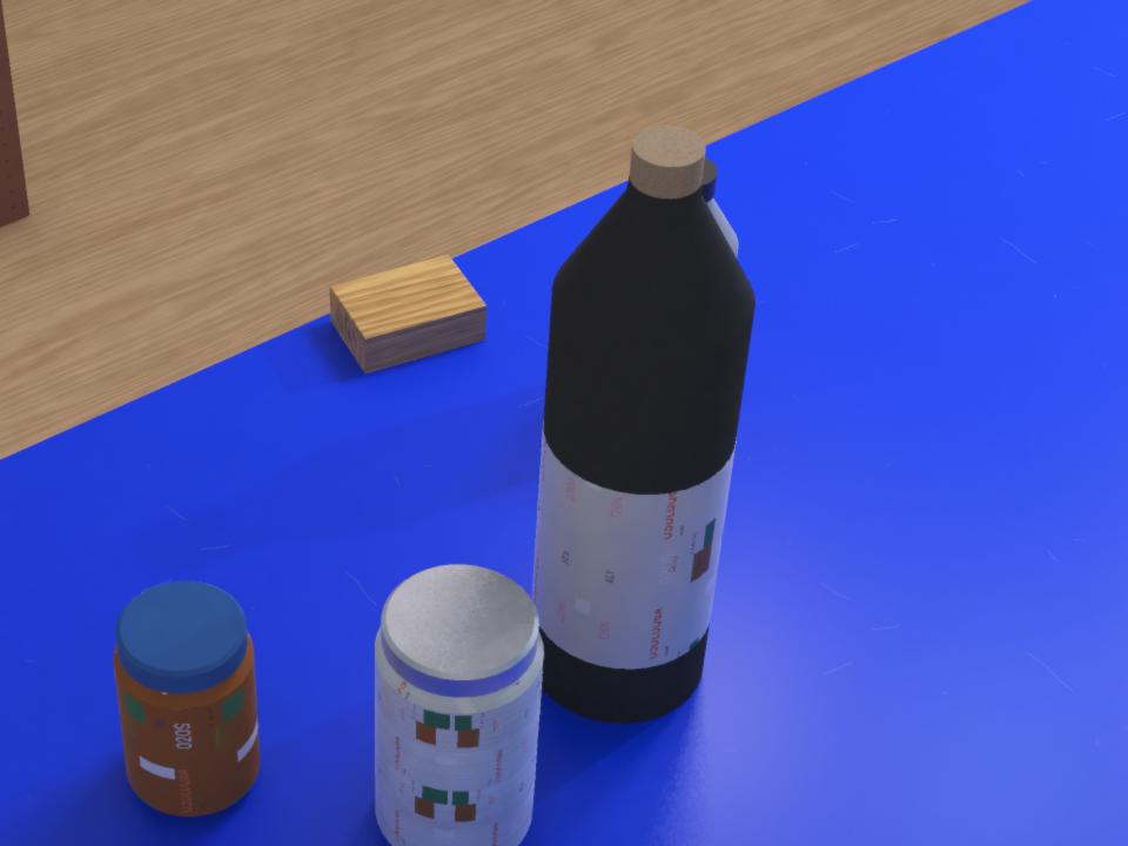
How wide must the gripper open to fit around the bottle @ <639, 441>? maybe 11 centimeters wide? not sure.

The width of the bottle @ <639, 441> is 9 centimeters.

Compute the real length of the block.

The true length of the block, not its pixel size, is 8 centimeters.

